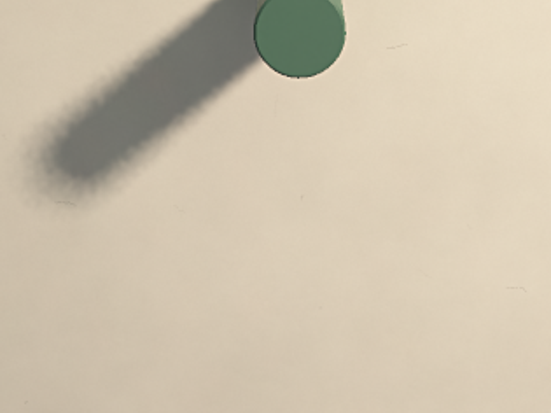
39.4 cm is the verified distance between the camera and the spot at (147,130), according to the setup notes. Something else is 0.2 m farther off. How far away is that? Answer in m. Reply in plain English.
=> Going by the figure you gave, it's 0.594 m.
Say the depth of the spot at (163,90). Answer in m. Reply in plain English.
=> The camera is 0.388 m from the spot at (163,90).
